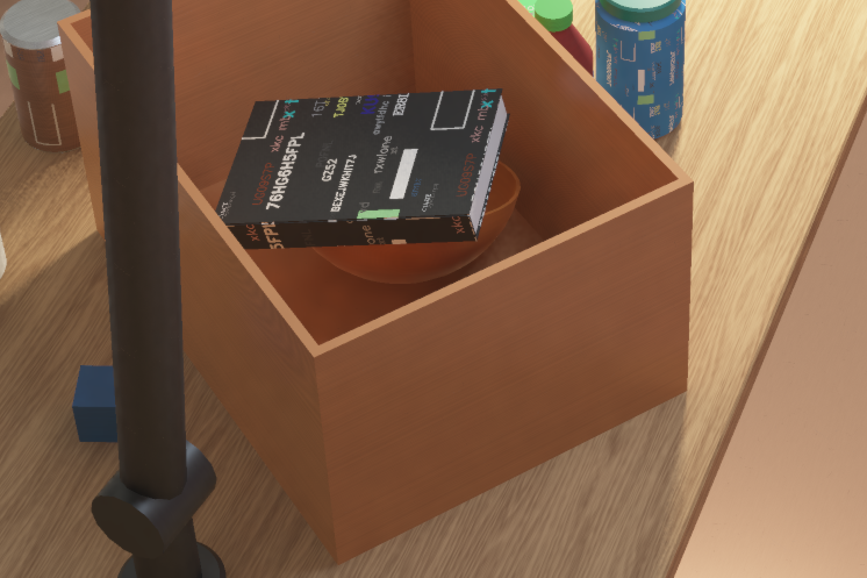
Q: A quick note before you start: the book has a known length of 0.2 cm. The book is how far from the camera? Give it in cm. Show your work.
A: 0.2 cm can't be right, so I'll go by the picture.
Real size ≈ 20.3 cm
Edge pixels: (229, 174), (496, 164)
Size in pixels = √((496 − 229)² + (174 − 164)²) = 267 px
Focal length ≈ 2610 px
Distance from the camera = focal length × real size / size in pixels = 2610 × 20.3 / 267 = 198.4 cm
